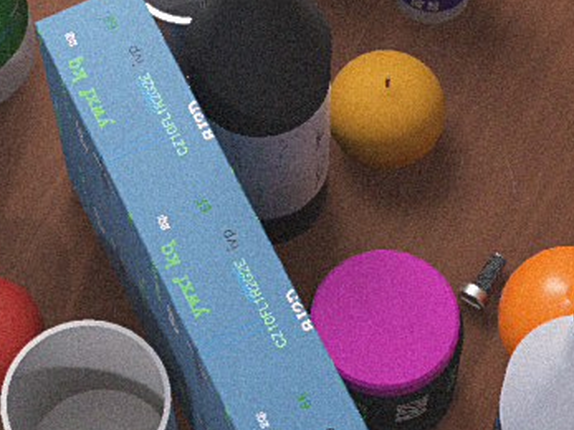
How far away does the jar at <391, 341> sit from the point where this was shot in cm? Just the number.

123.7

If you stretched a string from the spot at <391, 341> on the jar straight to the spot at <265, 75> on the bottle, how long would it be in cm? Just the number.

16.2

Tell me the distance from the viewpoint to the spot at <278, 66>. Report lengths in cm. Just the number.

118

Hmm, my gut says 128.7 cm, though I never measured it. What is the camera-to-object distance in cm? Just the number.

118

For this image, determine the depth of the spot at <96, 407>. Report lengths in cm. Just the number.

132.5

